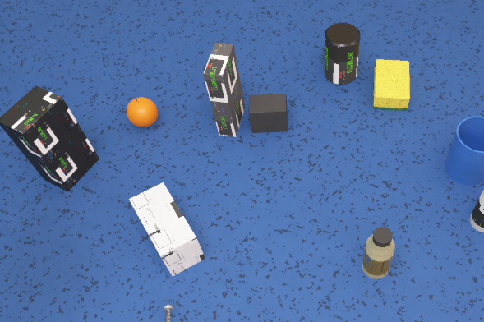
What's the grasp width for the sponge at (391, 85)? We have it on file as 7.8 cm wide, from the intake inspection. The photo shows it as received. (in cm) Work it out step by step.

Actual size ≈ 7.8 cm (from the question)
There's nothing to calculate: the width is 7.8 cm.
